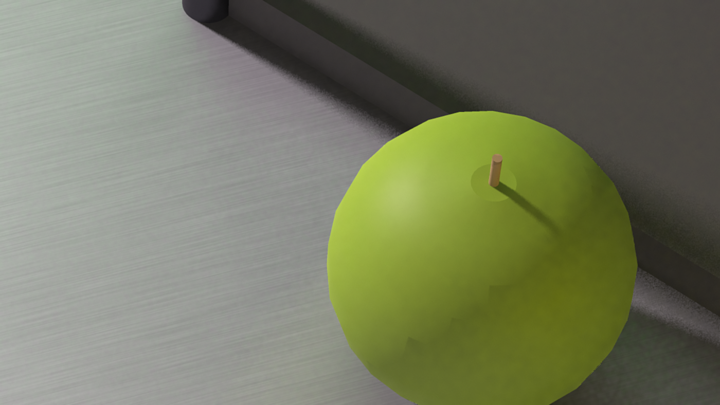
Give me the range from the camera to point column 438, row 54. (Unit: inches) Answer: 32.5
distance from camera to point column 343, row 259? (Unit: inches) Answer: 29.3
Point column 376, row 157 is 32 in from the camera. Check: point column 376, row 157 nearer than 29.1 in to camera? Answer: no
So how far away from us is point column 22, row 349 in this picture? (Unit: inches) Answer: 33.2
